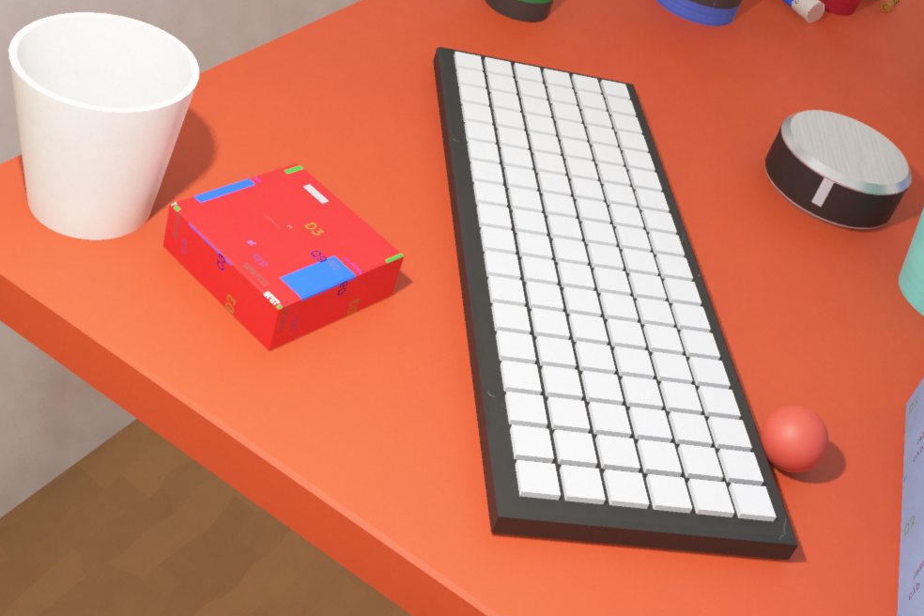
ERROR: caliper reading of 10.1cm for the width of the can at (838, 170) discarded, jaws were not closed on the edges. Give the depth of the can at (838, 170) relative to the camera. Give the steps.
Real span ≈ 8.3 cm
Edge pixels: (775, 139), (900, 201)
Span in pixels = sqrt((900 - 775)^2 + (201 - 139)^2) = 140 px
Focal length ≈ 1250 px
Distance from the camera = focal length * real span / span in pixels = 1250 * 8.3 / 140 = 74.1 cm
